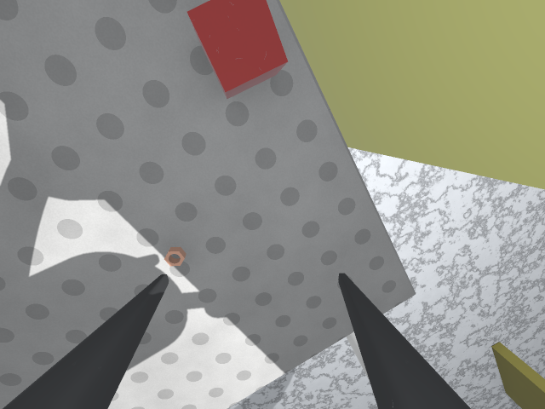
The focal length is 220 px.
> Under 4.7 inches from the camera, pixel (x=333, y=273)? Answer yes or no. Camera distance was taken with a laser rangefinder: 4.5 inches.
yes
